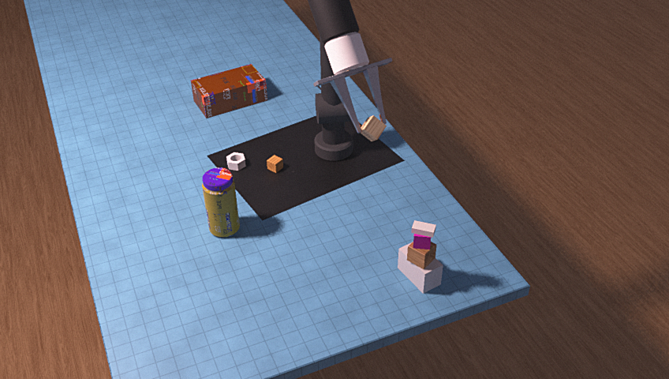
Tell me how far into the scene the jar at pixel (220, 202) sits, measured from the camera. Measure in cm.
143.3
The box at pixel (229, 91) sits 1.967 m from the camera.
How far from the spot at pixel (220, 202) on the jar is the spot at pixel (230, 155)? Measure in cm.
28.7
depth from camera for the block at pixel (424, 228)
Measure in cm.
142.4
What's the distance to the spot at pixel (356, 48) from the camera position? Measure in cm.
119.4
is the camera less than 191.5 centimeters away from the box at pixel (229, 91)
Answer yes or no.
no
